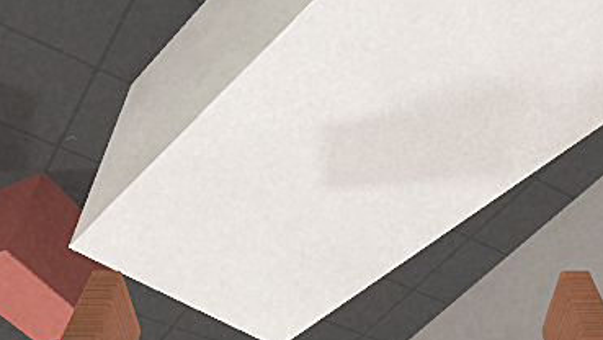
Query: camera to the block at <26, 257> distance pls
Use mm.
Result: About 245 millimeters from the camera.
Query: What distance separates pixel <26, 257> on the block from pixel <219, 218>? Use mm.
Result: 105 millimeters or so.
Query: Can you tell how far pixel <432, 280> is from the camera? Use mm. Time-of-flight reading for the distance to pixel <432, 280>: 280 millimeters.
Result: 280 millimeters, going by the figure you gave.
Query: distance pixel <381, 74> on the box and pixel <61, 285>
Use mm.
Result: I get 152 millimeters.
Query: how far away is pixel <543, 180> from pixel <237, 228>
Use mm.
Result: It comes to 130 millimeters.
